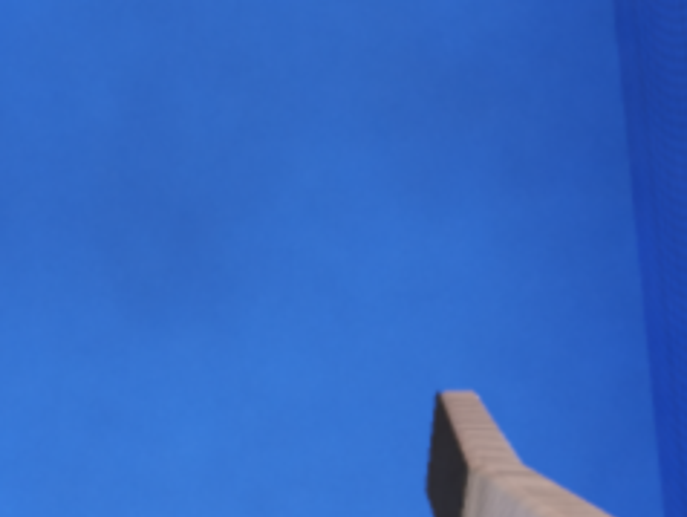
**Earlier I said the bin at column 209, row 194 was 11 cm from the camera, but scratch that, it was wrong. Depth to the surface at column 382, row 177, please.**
21.2 cm

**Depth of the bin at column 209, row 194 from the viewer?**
20.6 cm

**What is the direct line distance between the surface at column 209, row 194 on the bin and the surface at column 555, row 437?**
9.4 cm

